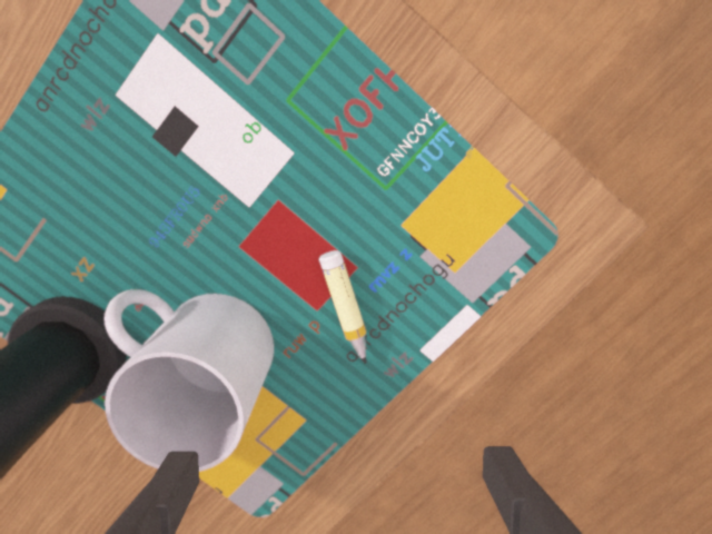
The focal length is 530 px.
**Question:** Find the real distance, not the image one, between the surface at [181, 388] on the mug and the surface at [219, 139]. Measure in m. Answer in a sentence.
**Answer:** Going straight from the surface at [181, 388] on the mug to the surface at [219, 139] covers 0.2 m.

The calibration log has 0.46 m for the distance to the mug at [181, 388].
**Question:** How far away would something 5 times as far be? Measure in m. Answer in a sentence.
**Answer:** It works out to 2.3 m.

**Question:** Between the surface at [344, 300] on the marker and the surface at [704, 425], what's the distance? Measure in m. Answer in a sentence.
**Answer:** Taking depth into account, the surface at [344, 300] on the marker and the surface at [704, 425] are 1.19 m apart.

